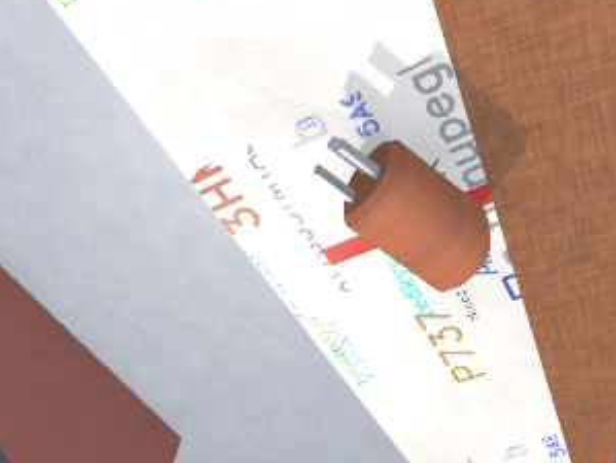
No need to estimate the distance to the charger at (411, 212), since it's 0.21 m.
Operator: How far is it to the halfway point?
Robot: 0.105 m
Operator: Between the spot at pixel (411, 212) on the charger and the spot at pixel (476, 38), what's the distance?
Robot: 0.06 m
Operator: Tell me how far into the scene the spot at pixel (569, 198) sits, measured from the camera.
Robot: 0.239 m
